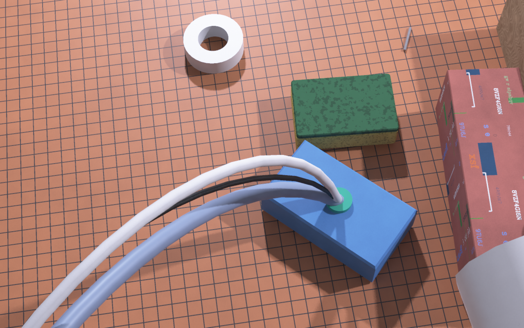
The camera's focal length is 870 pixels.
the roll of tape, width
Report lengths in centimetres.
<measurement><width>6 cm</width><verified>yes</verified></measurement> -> 6
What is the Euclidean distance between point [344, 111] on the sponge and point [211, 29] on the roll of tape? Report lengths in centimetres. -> 17.3
